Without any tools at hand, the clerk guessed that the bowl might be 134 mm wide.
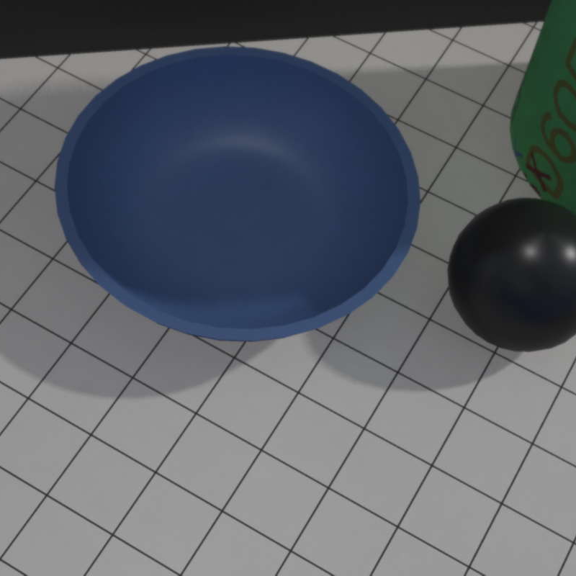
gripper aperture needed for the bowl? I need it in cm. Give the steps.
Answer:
Distance from the camera ≈ 30.4 cm
Endpoints: (55, 186), (419, 202)
Size in the image = √((419 − 55)² + (202 − 186)²) = 364 px
Focal length ≈ 1270 px
Physical size = distance from the camera × size in the image / focal length = 30.4 × 364 / 1270 = 8.7 cm
